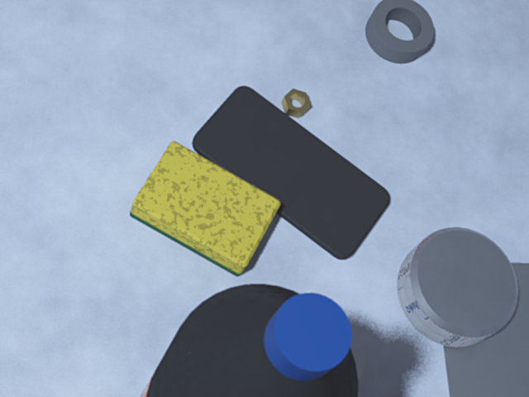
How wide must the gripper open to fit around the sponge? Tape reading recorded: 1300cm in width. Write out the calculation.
1300cm can't be right, so I'll go by the picture.
Depth ≈ 68.5 cm
Edges: (182, 246), (225, 170)
Size in the image = √((225 − 182)² + (246 − 170)²) = 87 px
Focal length ≈ 950 px
Actual size = depth × size in the image / focal length = 68.5 × 87 / 950 = 6.3 cm
